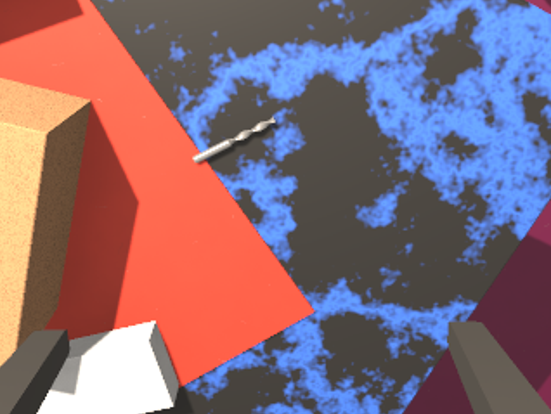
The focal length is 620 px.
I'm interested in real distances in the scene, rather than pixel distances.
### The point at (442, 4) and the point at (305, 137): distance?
128 millimeters

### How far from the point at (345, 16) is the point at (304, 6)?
29 millimeters

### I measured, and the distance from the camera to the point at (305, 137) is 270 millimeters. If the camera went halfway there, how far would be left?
135 millimeters

